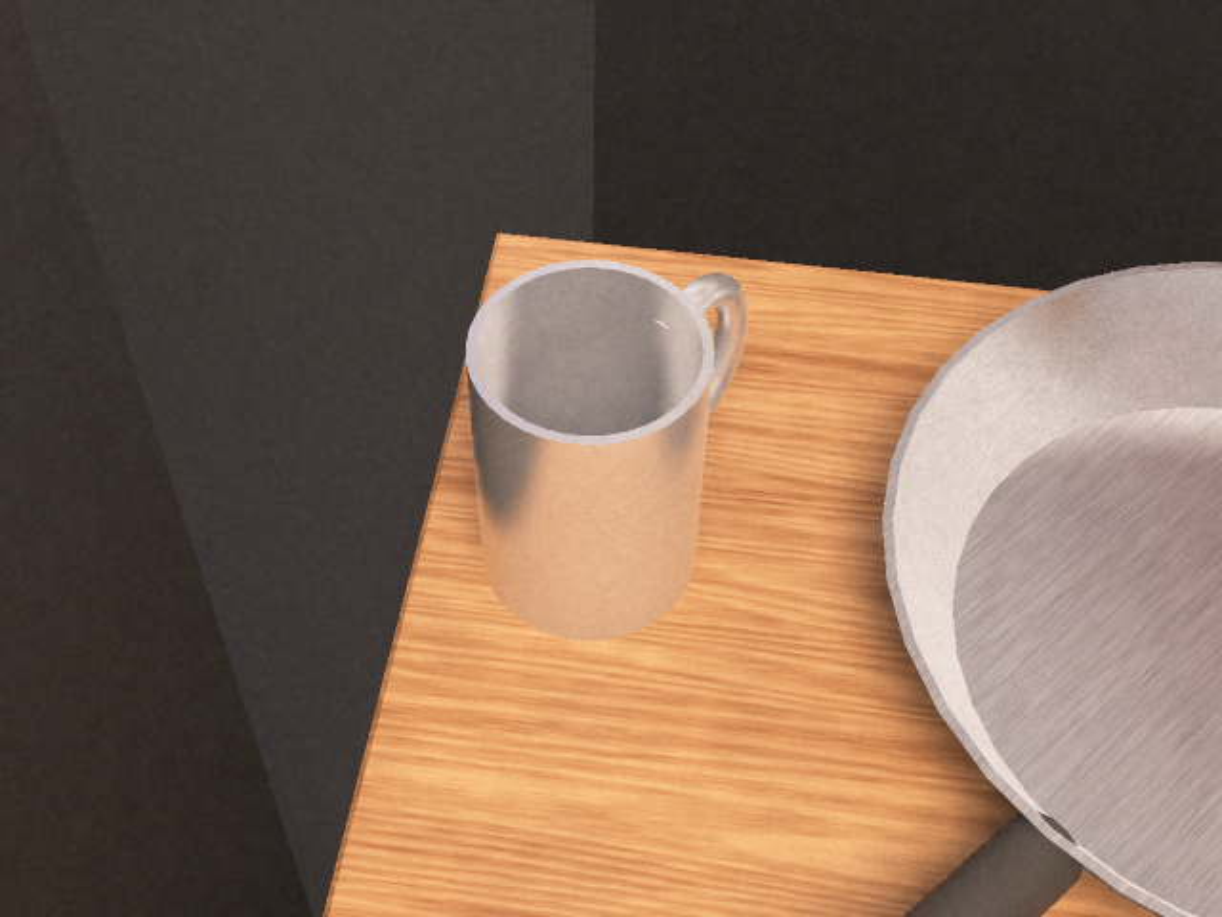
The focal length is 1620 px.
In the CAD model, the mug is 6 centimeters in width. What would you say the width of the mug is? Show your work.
True size = 6.0 cm (as stated)
No estimate is needed, so the answer is 6.0 cm.
